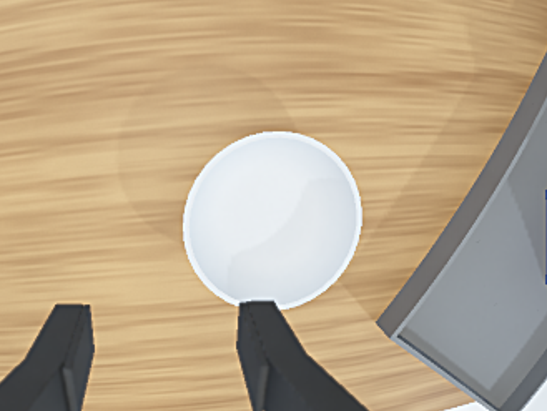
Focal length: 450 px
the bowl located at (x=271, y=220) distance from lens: 245 millimeters
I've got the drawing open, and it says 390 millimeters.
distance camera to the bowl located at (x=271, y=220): 390 millimeters
